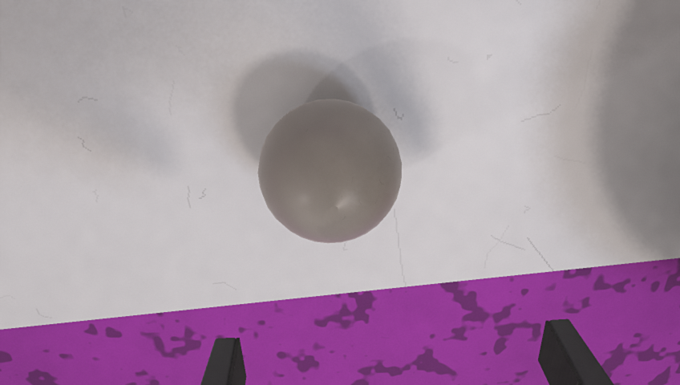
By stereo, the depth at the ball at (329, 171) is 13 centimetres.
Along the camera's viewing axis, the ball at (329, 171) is 13 centimetres out.
